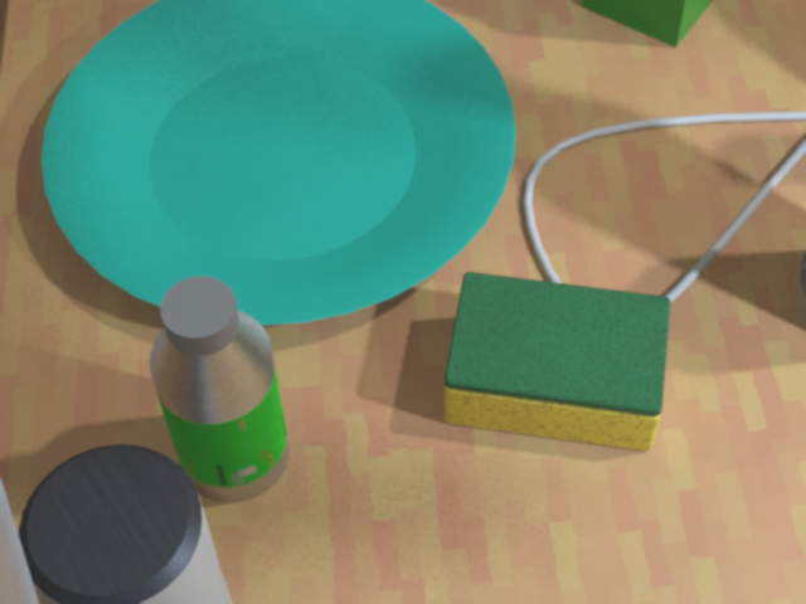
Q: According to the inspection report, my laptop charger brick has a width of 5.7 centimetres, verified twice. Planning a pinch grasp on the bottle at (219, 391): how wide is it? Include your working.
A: Depth ≈ 58.1 cm
Edges: (161, 405), (276, 372)
Size in the image = √((276 − 161)² + (405 − 372)²) = 120 px
Focal length ≈ 1390 px
Actual size = depth × size in the image ÷ focal length = 58.1 × 120 ÷ 1390 = 5.0 cm
